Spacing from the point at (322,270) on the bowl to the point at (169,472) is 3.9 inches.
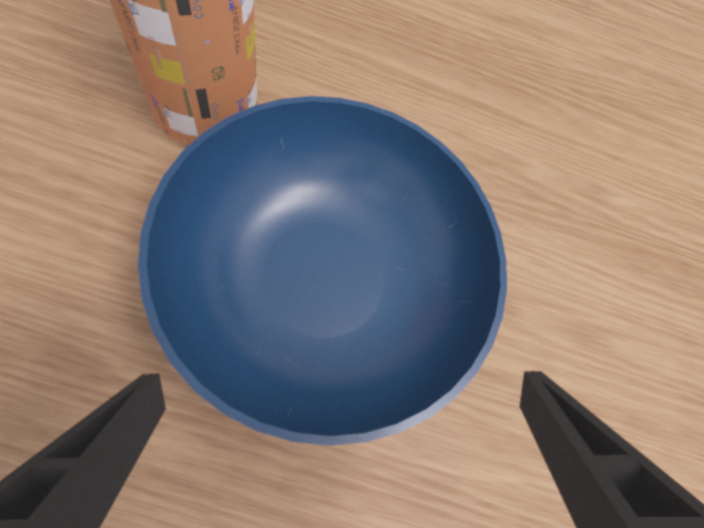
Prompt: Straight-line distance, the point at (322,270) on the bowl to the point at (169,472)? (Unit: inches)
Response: 3.9

